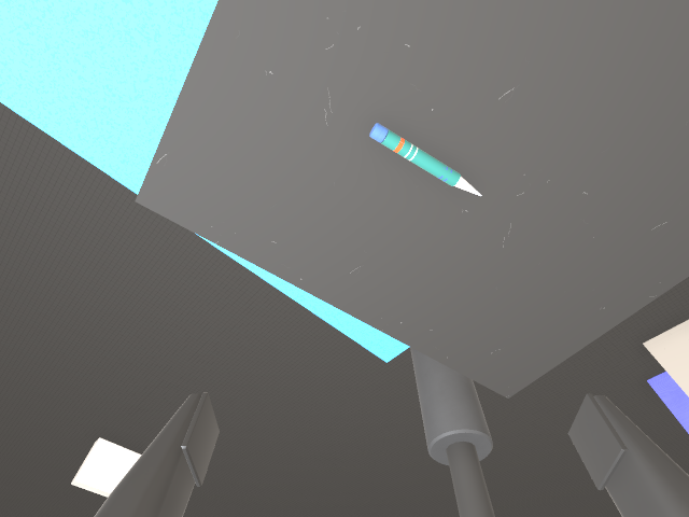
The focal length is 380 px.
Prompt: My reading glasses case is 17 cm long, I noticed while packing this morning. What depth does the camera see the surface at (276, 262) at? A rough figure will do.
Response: It's about 39 cm away.

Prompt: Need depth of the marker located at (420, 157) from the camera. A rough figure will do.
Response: Looks like 31 cm.

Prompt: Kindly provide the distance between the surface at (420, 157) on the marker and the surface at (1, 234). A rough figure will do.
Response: That's roughly 151 cm.

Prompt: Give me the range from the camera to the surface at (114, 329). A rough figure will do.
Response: About 148 cm.

